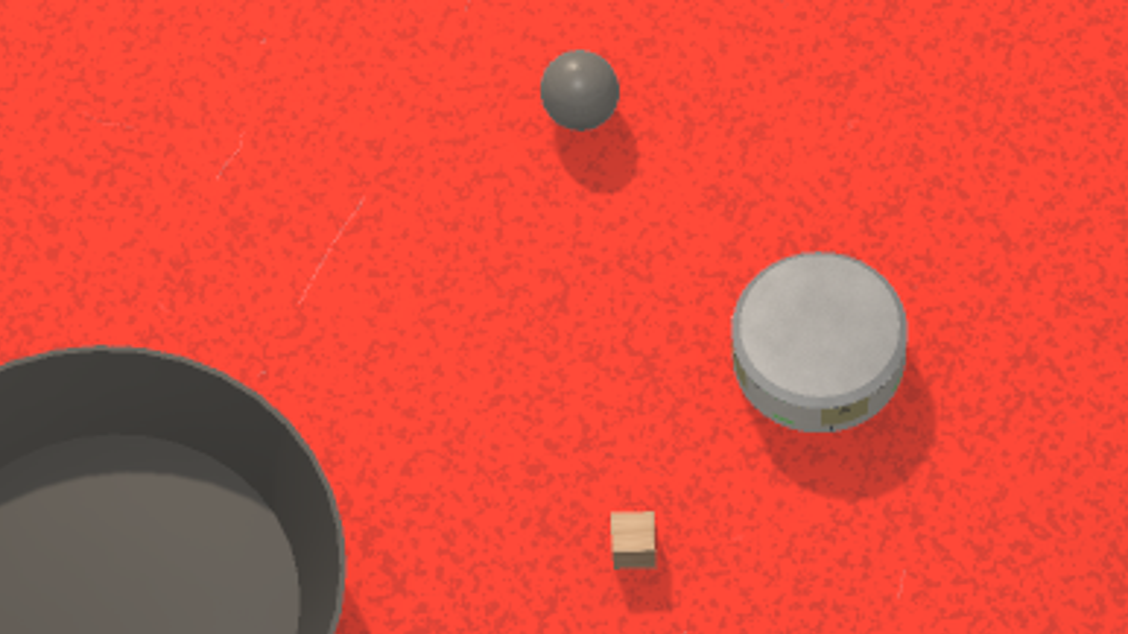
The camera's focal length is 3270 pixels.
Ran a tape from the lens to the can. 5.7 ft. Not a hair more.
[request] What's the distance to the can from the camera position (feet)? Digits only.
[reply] 5.7
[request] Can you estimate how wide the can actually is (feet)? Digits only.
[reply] 0.3
